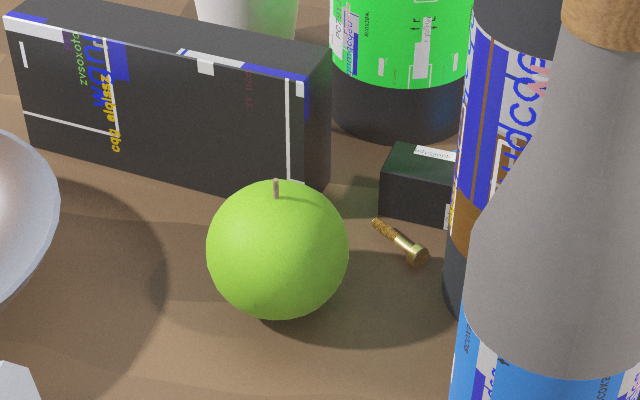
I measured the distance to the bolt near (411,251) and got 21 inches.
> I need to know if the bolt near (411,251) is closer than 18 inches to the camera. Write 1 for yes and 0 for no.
0
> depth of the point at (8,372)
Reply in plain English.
The range from the camera to the point at (8,372) is 10 inches.
